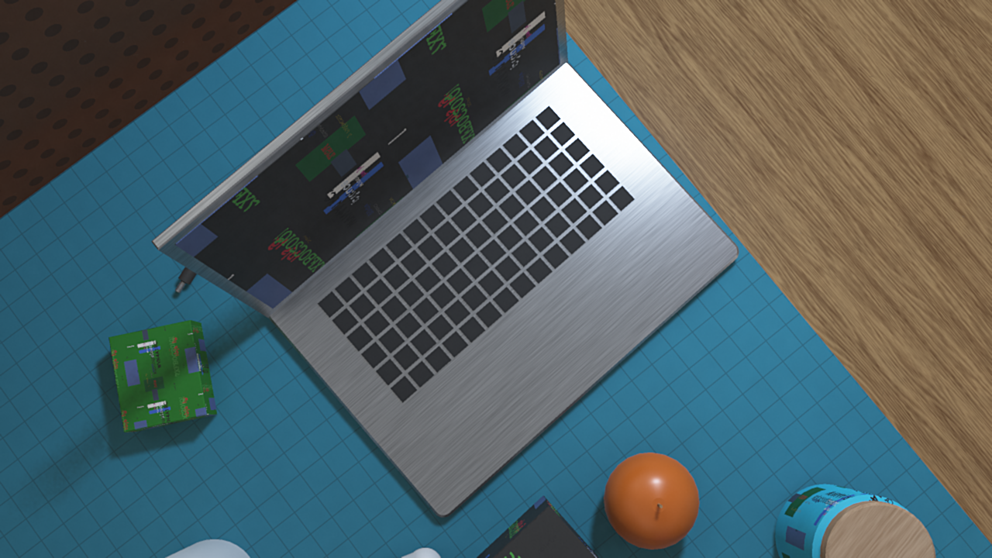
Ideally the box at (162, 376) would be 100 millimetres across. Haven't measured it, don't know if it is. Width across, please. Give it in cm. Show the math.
Depth ≈ 78.1 cm
Edges: (116, 384), (208, 367)
Apparent span = √((208 - 116)² + (384 - 367)²) = 94 px
Focal length ≈ 950 px
True span = depth · apparent span / focal length = 78.1 · 94 / 950 = 7.7 cm
